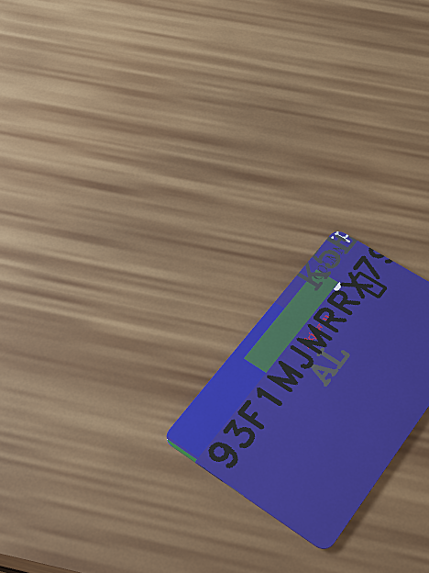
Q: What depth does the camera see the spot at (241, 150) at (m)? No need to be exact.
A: 0.31 meters.
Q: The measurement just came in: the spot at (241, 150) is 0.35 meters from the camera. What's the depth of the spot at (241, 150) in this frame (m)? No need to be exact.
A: 0.35 meters.
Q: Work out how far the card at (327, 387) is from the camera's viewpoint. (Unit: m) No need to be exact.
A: 0.3 meters.
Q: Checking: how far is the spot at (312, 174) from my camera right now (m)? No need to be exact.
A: 0.34 meters.
